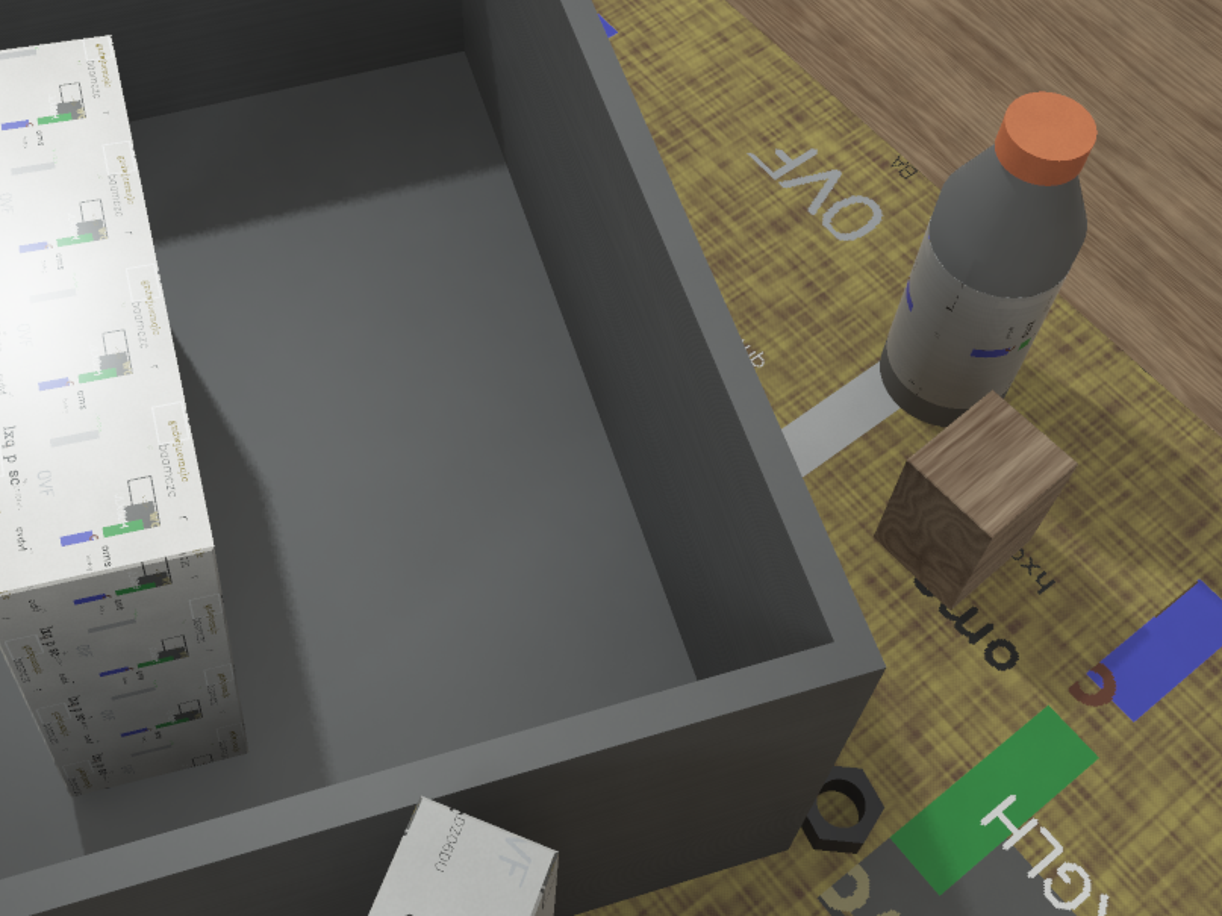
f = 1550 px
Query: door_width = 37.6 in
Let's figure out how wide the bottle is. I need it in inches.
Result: 2 in
